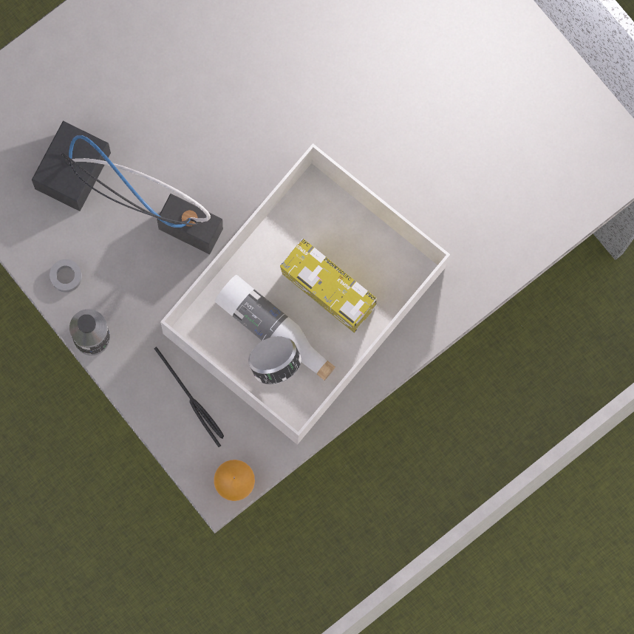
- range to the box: 427 cm
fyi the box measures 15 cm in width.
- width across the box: 15 cm
